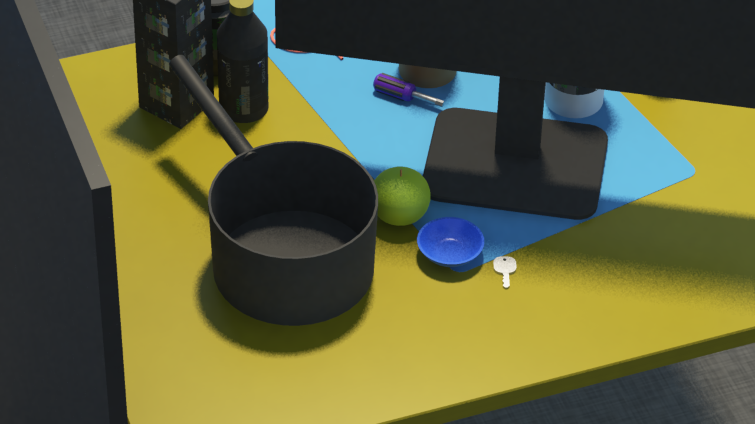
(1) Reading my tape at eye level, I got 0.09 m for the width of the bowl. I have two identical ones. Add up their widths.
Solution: 0.18 m.
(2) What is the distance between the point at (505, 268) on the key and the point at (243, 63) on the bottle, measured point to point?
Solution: 0.47 m.
